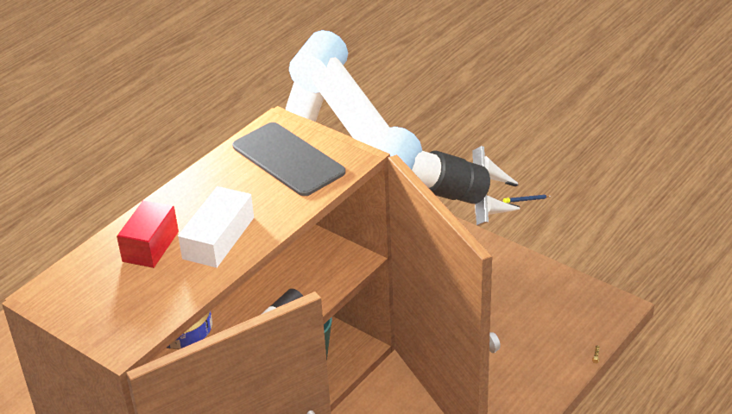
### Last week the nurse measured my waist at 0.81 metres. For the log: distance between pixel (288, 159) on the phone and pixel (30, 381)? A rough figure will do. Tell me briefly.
About 0.4 metres.

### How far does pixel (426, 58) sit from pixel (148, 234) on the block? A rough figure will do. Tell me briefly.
Roughly 2.5 metres in a straight line.

